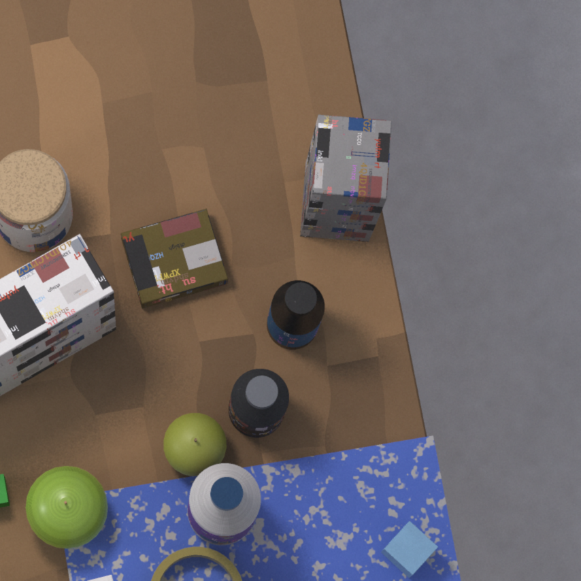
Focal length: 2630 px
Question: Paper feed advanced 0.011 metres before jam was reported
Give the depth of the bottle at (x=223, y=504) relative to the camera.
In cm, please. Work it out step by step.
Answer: Real size ~ 6.5 cm
Edges: (190, 493), (256, 515)
Size in pixels = sqrt((256 - 190)**2 + (515 - 493)**2) = 70 px
Depth = focal length * real size / size in pixels = 2630 * 6.5 / 70 = 244.2 cm
